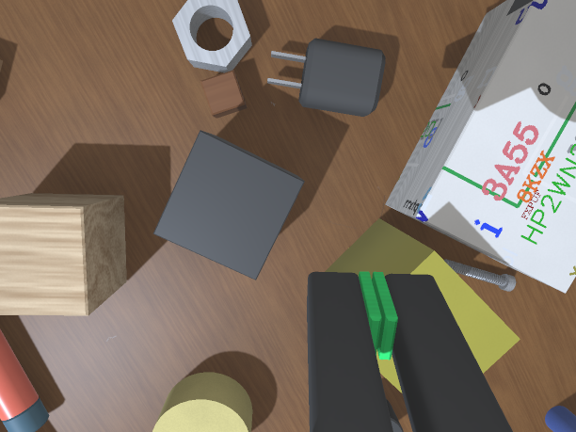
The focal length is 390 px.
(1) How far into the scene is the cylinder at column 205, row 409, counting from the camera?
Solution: 206 mm
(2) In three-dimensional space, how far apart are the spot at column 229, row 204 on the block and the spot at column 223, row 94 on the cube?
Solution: 59 mm
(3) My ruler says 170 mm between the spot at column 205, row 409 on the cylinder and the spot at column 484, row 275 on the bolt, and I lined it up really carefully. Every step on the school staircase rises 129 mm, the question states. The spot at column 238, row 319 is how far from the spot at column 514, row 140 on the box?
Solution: 168 mm
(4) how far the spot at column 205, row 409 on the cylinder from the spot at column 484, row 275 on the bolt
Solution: 170 mm
